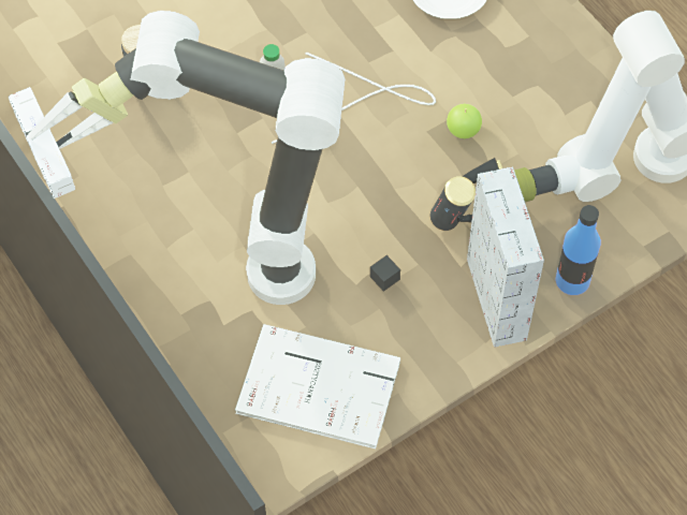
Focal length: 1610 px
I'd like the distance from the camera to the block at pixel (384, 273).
9.1 feet.

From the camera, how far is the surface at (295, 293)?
9.1 feet.

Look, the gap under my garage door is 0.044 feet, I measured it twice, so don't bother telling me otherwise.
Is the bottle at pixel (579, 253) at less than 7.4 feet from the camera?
No.

